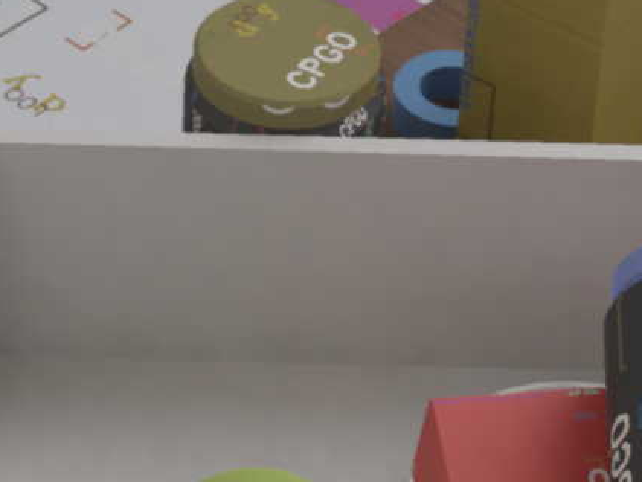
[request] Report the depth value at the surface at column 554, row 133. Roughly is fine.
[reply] Maybe 1.7 meters.
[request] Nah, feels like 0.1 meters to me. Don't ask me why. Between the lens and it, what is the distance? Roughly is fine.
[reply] 1.7 meters from the camera.
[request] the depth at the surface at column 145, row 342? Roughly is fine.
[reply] It's 1.7 meters away.
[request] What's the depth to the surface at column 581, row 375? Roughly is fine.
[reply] Roughly 1.7 meters.
